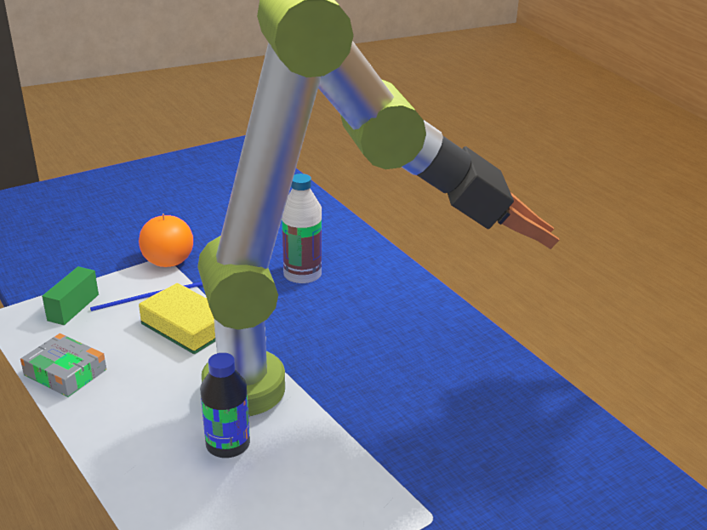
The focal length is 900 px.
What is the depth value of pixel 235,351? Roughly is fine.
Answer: 111 centimeters
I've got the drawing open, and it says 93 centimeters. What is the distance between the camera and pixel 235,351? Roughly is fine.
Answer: 93 centimeters
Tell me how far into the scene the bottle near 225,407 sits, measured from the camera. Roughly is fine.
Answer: 87 centimeters
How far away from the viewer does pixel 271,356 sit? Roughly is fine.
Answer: 100 centimeters
